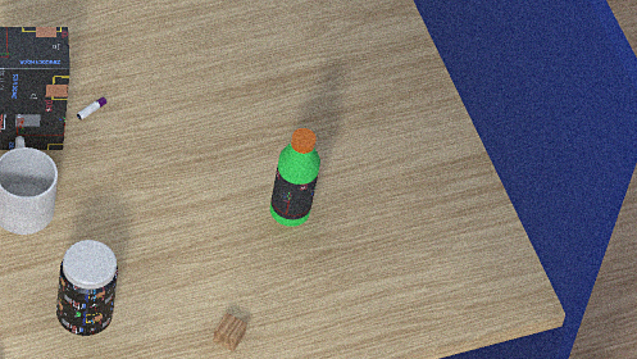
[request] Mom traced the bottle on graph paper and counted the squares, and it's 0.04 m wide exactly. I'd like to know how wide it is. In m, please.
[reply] 0.04 m
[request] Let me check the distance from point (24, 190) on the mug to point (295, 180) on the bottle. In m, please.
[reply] 0.27 m
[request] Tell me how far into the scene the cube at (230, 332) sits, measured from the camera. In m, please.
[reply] 2.93 m
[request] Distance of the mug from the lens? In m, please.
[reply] 3.02 m
